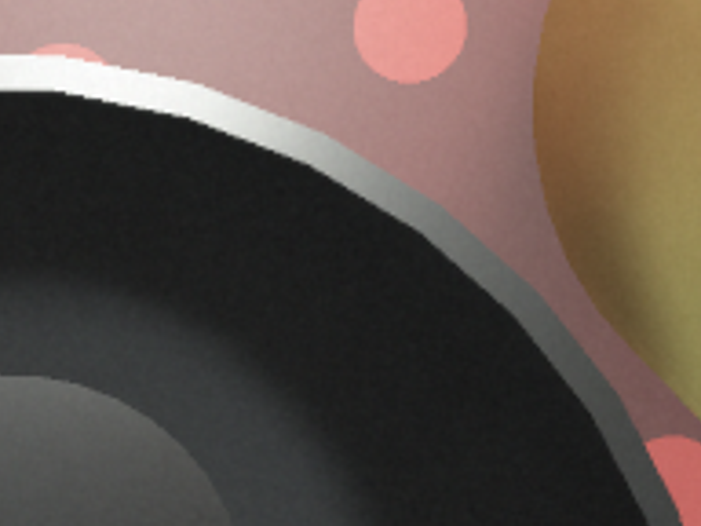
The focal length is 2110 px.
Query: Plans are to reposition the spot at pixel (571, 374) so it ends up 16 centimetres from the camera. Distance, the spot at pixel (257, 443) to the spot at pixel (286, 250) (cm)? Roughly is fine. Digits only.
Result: 3
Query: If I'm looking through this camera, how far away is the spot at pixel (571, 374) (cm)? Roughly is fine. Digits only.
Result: 19
